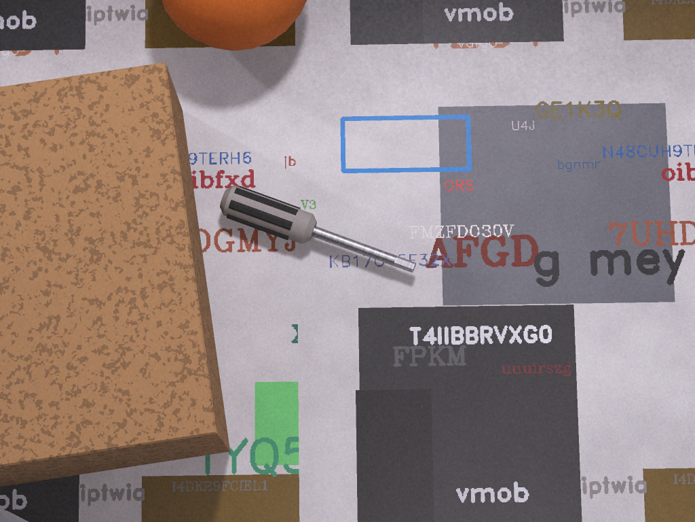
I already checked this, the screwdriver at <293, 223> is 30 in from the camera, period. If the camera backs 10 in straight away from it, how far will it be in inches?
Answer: 40 in
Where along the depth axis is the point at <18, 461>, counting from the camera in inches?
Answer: about 27.2 in
